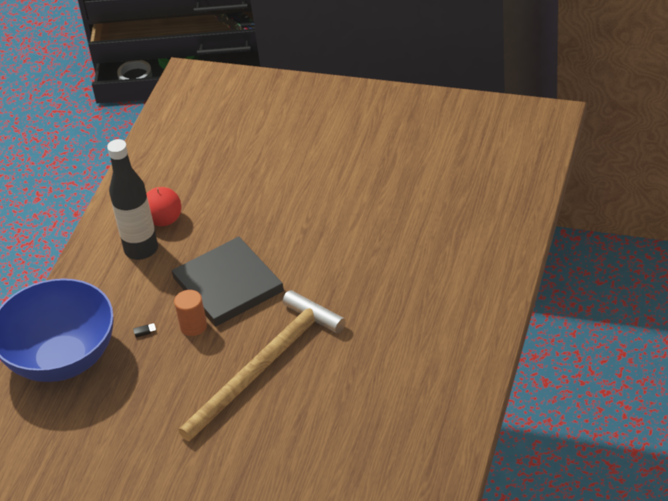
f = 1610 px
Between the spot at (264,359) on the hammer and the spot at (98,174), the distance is 1.79 m.
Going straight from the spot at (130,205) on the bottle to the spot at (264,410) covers 0.43 m.
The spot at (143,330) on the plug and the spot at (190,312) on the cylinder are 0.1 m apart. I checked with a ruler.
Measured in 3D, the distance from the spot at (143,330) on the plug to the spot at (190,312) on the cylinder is 0.1 m.
